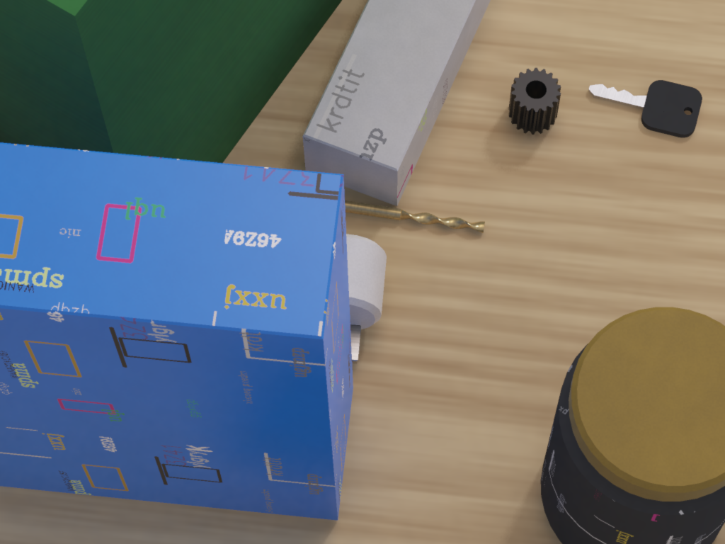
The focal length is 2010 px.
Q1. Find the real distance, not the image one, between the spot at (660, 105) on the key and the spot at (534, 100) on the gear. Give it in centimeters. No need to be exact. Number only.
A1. 6

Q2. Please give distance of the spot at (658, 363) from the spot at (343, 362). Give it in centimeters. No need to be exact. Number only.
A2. 12

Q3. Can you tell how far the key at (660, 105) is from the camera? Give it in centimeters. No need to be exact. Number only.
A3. 91

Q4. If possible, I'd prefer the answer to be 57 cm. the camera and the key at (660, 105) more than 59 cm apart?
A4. yep

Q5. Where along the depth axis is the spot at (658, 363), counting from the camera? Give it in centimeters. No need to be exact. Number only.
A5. 74

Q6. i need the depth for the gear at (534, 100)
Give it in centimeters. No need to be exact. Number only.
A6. 89

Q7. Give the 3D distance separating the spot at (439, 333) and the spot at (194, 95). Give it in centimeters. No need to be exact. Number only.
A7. 15

